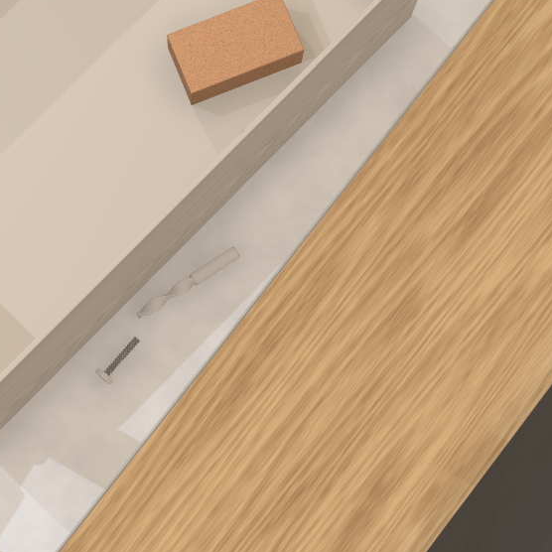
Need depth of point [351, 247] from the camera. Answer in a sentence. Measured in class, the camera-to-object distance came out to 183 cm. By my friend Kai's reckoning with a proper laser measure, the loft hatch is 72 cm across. It's 183 cm, as stated.
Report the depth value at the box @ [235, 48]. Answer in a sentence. That's 123 cm.
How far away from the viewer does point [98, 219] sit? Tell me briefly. Depth: 124 cm.
